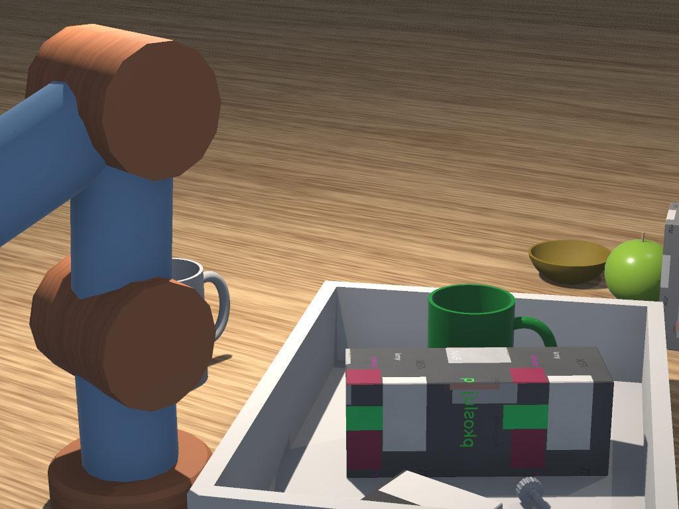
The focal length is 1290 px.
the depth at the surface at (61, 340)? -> 0.88 m
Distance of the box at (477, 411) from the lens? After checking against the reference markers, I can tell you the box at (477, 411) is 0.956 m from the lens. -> 0.956 m
